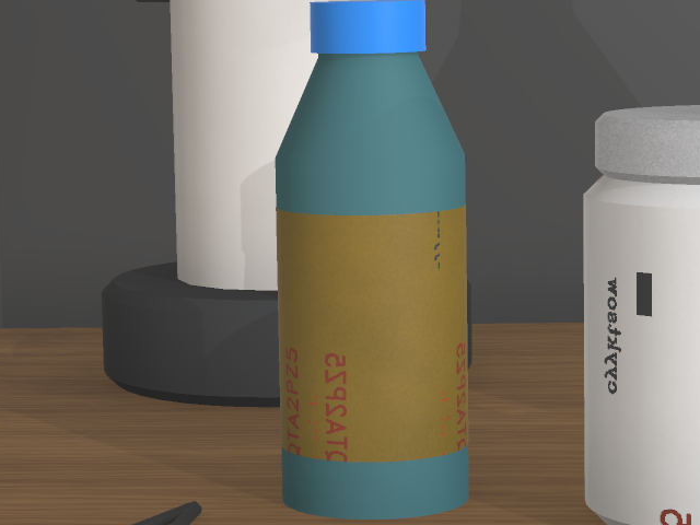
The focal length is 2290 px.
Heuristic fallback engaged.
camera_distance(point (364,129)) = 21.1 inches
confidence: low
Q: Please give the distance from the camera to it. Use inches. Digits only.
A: 22.8
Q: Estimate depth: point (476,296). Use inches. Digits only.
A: 35.7
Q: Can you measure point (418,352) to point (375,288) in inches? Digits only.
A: 0.8
